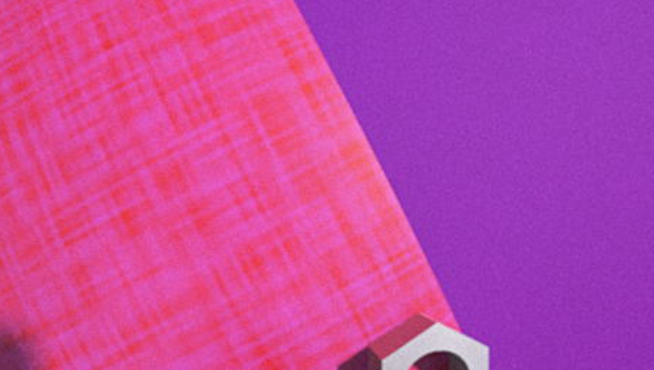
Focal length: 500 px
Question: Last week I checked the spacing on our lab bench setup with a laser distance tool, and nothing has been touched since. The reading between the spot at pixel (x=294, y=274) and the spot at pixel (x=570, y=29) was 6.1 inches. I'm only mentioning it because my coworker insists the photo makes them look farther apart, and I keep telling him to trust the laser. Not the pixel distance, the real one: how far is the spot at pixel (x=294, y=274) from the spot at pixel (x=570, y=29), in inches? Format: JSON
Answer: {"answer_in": 6.1}

